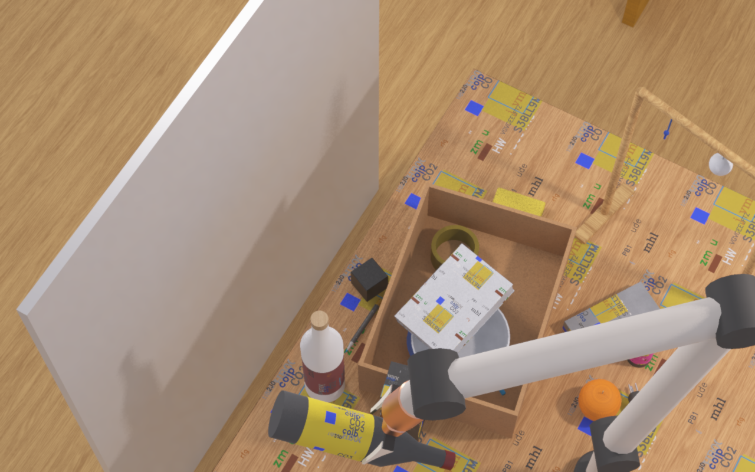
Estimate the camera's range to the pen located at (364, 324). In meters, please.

2.73

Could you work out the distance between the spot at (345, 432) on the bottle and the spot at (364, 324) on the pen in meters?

0.53

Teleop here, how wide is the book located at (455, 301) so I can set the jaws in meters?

0.13

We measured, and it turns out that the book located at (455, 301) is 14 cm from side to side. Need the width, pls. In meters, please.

0.14

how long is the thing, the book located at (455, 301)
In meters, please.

0.2

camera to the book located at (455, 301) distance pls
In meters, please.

2.76

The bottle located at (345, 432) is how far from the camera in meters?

2.33

